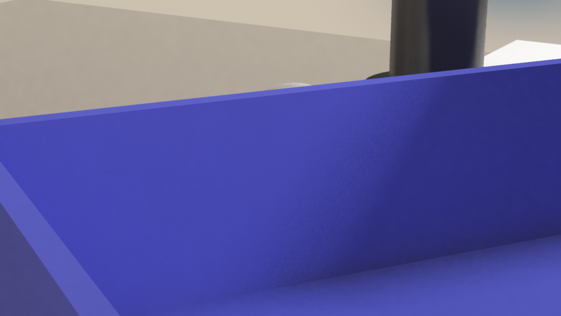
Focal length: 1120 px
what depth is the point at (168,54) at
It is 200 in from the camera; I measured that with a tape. 200 in
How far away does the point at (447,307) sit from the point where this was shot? 15.5 in
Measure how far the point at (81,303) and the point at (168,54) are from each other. 193 in
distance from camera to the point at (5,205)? 11 in
